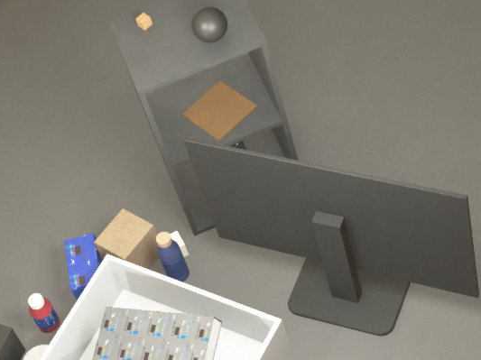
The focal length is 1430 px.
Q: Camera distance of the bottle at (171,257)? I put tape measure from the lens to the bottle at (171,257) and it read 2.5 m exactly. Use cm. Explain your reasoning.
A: Depth ~ 250.0 cm (given)
There's nothing to calculate: the depth is 250.0 cm.
